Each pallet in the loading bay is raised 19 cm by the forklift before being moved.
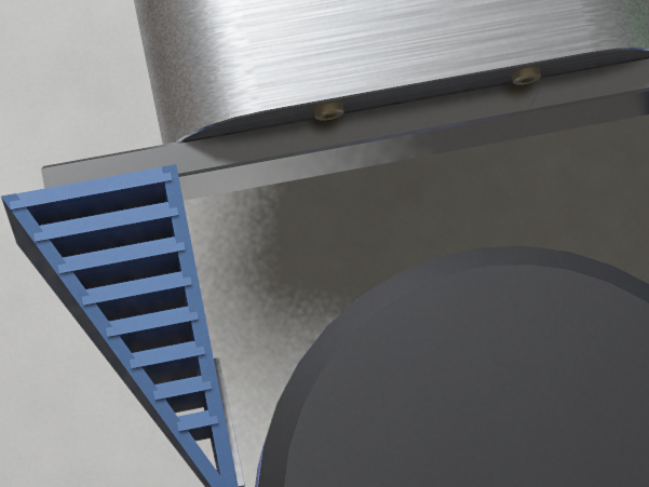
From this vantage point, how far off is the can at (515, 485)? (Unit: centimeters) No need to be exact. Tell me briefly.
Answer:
The can at (515, 485) is at a depth of 35 cm.
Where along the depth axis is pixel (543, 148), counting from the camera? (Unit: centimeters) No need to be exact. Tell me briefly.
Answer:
The depth of pixel (543, 148) is 69 cm.
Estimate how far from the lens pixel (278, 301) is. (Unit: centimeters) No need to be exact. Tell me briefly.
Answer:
The depth of pixel (278, 301) is 67 cm.
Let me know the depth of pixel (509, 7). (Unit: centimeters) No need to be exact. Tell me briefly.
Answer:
The camera sees pixel (509, 7) at a depth of 37 cm.
